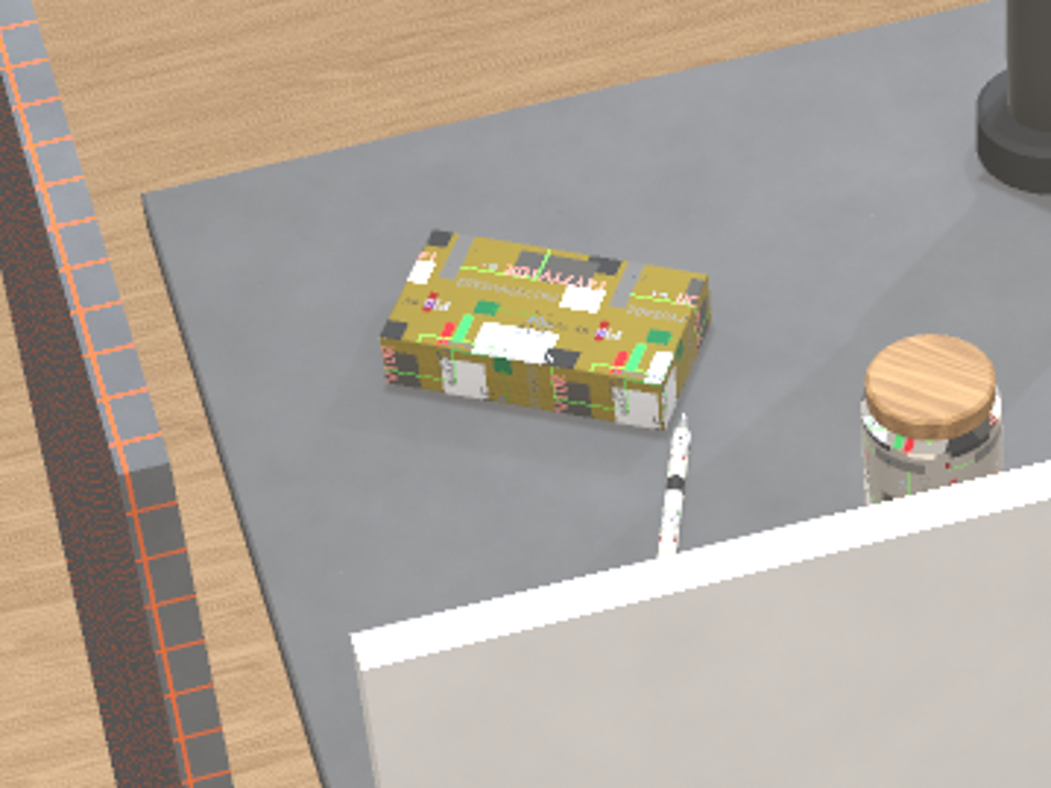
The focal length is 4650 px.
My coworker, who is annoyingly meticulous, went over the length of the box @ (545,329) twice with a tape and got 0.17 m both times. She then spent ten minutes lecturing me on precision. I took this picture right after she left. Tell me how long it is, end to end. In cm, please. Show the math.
True size ≈ 17.0 cm (as stated)
No estimate is needed, so the answer is 17.0 cm.
